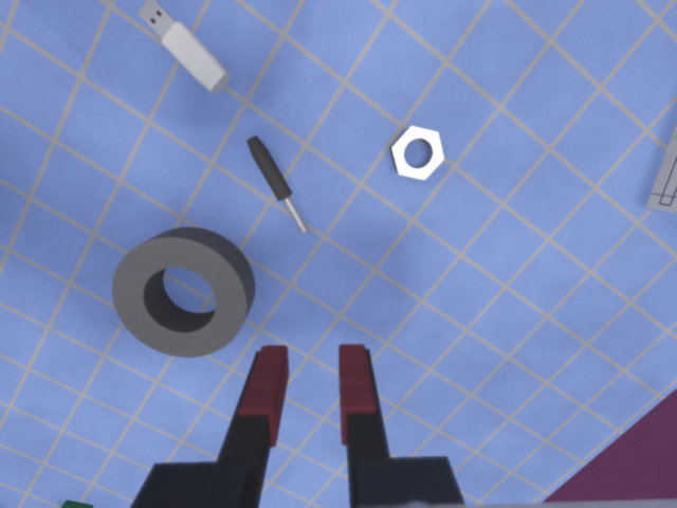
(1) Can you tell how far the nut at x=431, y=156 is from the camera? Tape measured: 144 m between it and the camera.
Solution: It looks closer to 144 millimetres, so I'd double-check that 144 m.
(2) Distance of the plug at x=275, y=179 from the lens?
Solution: Approx. 146 millimetres
